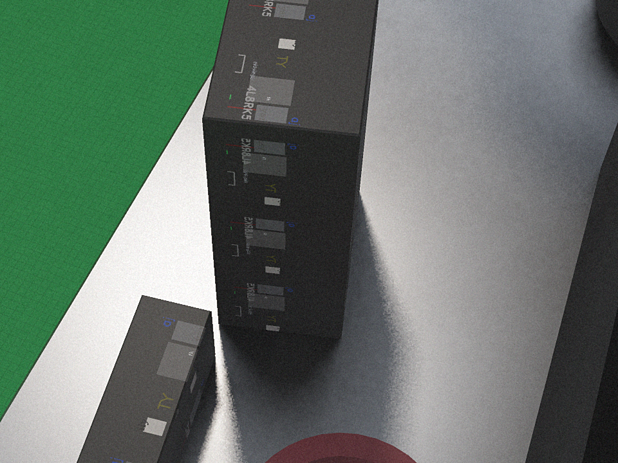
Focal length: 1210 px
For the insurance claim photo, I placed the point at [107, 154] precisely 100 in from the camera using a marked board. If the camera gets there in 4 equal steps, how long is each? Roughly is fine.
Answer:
25 in.
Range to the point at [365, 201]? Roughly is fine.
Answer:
37 in.
